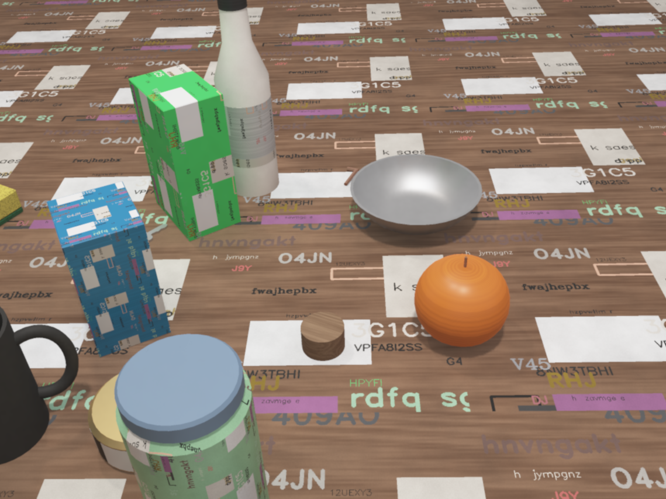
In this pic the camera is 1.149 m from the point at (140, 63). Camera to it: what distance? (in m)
1.149 m
